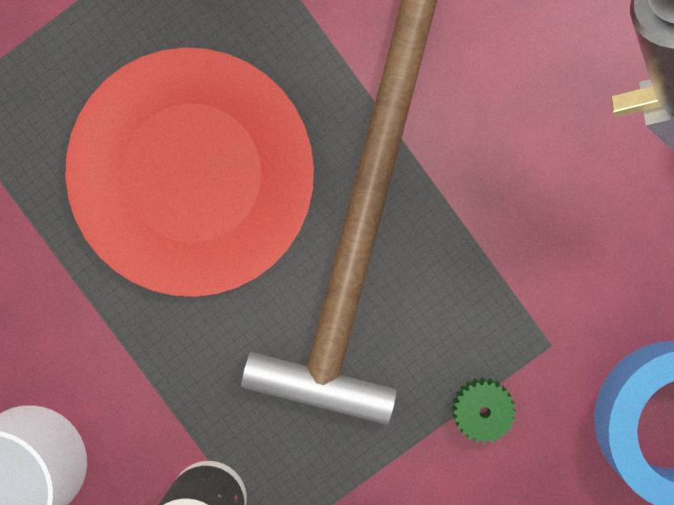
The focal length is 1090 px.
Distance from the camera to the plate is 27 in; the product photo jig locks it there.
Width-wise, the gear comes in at 1.5 in.
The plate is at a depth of 27 in.
